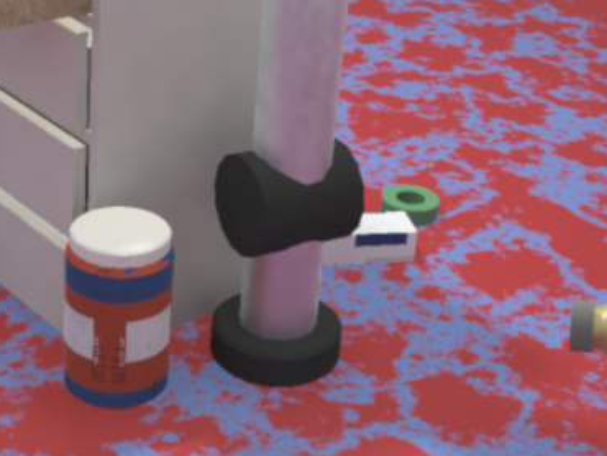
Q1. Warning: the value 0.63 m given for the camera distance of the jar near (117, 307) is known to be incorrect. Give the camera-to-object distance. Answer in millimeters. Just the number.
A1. 1123

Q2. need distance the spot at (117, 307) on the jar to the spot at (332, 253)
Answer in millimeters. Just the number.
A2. 341

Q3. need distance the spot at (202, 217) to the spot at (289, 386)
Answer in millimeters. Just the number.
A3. 170

